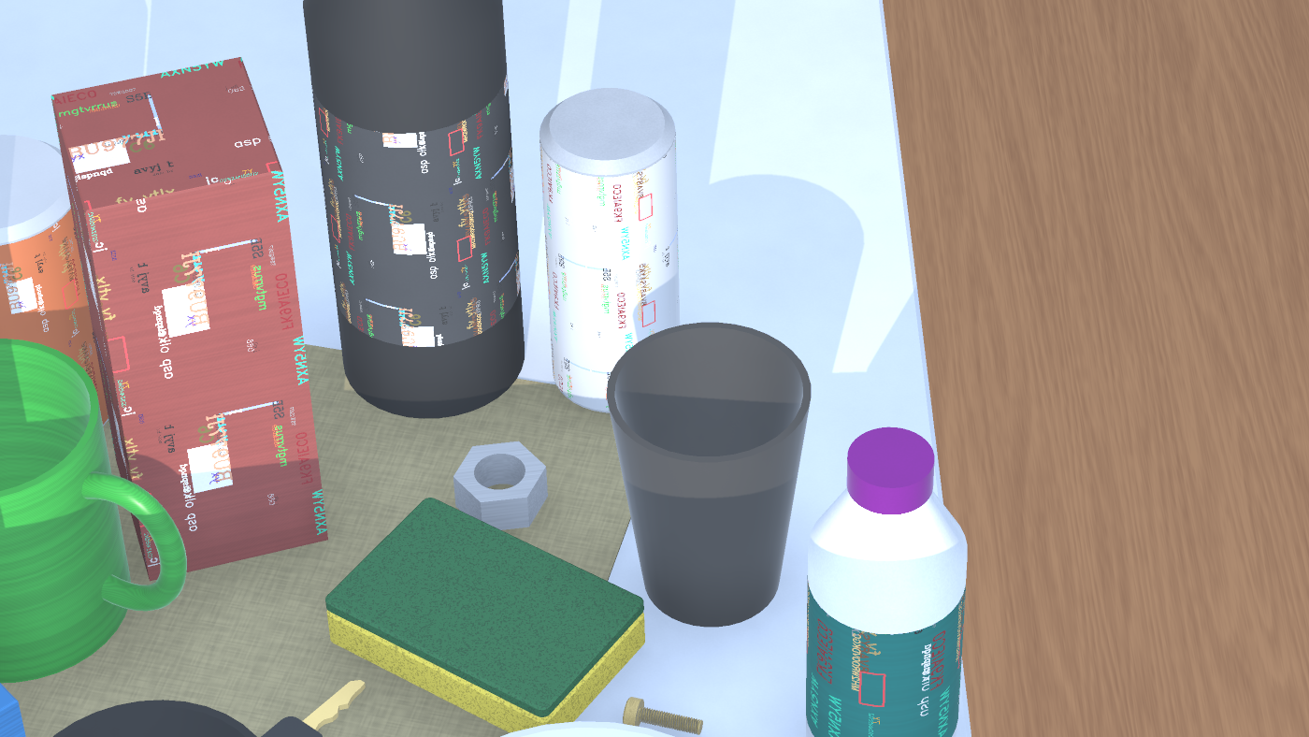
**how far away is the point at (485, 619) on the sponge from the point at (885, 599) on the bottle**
17.7cm

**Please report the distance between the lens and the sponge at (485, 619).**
129.4cm

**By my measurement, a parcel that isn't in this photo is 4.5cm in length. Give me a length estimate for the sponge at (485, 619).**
10.7cm

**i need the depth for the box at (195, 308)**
126.2cm

